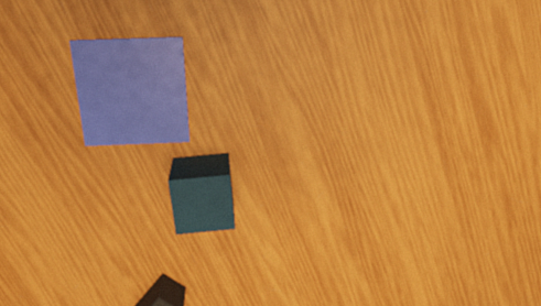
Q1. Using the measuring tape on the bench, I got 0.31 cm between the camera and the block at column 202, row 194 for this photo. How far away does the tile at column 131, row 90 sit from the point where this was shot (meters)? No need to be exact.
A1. 0.32m

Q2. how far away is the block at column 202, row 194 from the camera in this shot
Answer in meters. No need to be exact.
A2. Roughly 0.31m. The 0.31 cm figure must have the wrong number or unit.

